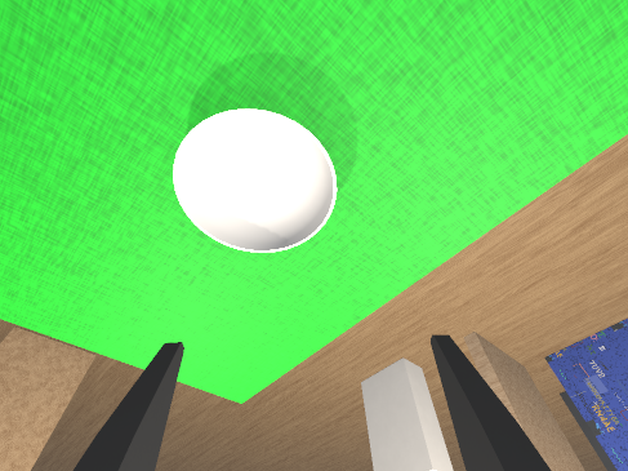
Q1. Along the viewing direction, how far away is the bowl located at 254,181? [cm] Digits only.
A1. 30.9

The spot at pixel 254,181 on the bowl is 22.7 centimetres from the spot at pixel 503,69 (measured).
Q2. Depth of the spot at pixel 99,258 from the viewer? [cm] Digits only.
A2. 36.6

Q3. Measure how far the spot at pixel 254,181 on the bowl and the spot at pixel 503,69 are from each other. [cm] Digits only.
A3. 22.7

